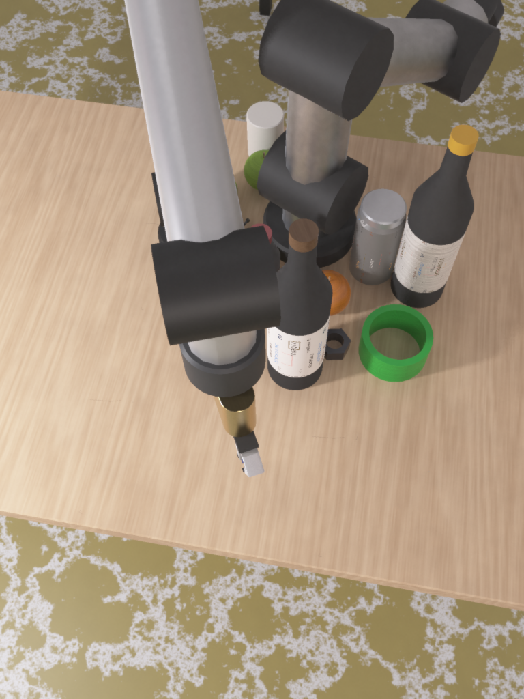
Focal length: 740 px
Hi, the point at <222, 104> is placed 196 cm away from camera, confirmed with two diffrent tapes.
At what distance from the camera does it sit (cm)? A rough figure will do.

196

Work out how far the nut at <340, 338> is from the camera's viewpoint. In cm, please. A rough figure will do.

95

